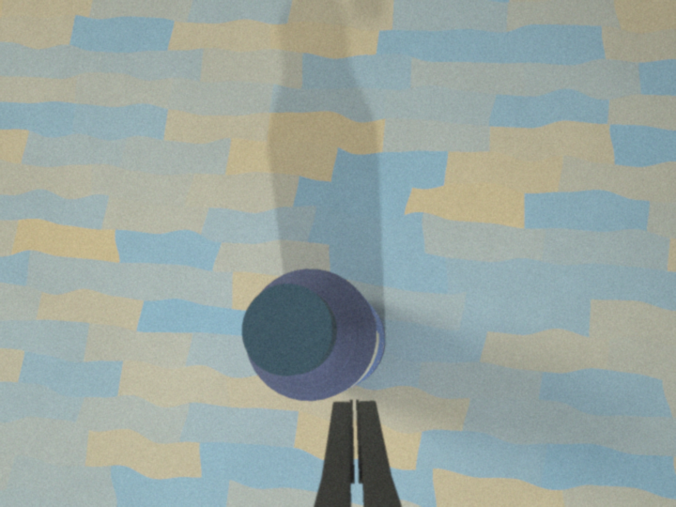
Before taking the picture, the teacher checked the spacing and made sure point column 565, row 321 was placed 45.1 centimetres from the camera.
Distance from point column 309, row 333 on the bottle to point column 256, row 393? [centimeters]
about 21.4 centimetres

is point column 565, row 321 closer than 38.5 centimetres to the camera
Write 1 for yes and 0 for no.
0

